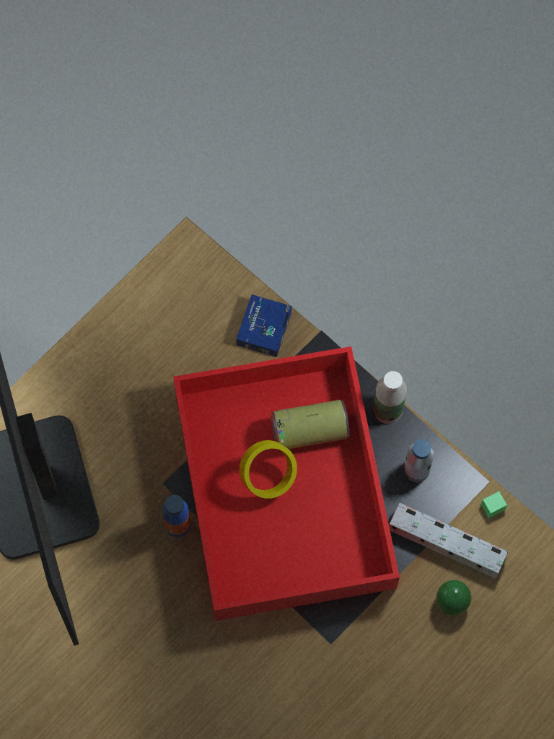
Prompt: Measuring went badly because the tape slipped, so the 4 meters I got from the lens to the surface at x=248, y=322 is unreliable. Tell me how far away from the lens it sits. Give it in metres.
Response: 3.32 meters.

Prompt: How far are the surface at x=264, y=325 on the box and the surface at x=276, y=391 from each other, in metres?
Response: 0.11 meters.

